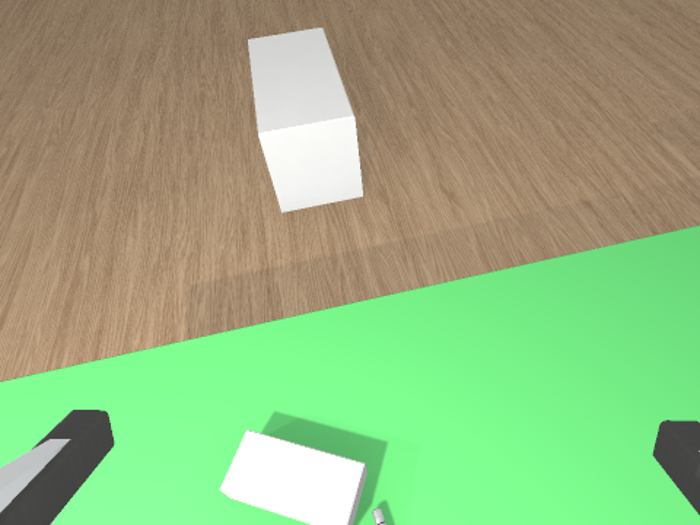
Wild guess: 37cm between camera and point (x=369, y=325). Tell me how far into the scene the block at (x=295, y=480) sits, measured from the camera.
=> roughly 30.4cm
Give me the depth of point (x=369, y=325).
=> roughly 40.3cm
